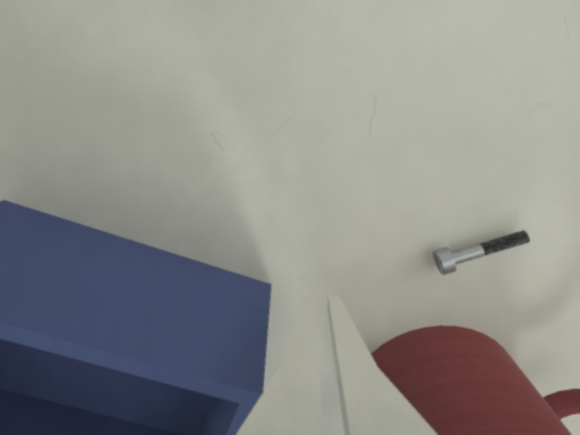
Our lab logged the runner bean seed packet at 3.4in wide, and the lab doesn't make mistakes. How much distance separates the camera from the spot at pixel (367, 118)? 5.9in
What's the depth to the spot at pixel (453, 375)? 6.1in
